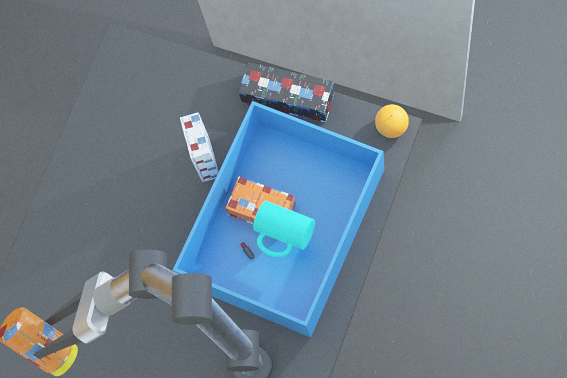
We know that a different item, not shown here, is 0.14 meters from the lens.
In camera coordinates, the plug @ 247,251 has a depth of 2.8 meters.
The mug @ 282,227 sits 2.69 meters from the camera.
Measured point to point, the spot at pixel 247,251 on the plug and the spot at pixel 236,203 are 0.11 meters apart.
